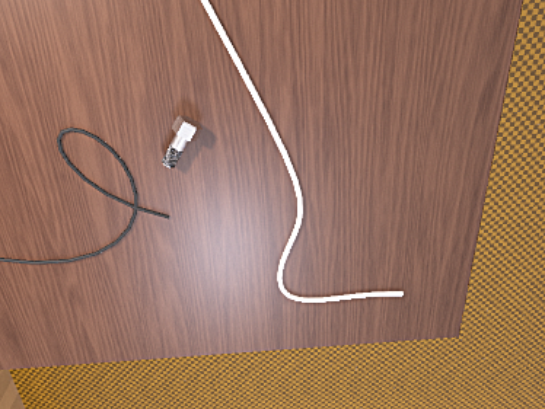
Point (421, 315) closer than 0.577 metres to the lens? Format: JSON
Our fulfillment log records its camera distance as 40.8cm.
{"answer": true}
